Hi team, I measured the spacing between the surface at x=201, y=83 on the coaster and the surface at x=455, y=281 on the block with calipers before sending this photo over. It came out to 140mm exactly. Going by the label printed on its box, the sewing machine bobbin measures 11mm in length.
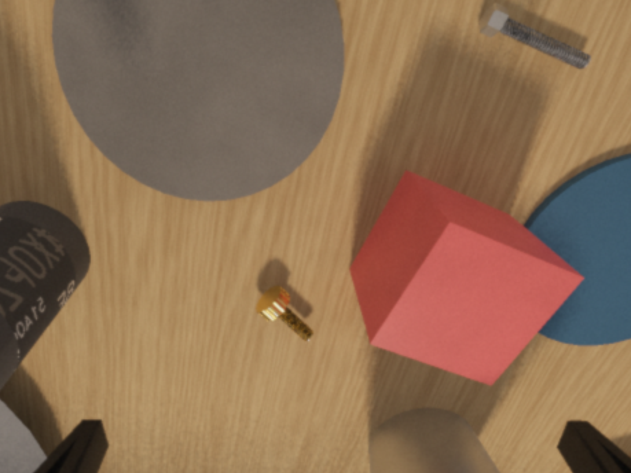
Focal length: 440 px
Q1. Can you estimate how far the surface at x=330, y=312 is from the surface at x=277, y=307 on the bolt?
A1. approximately 41mm

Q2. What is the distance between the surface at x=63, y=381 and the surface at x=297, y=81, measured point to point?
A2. approximately 240mm

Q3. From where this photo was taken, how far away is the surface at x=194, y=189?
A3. approximately 216mm

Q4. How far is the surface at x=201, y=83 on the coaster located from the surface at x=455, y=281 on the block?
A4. 140mm

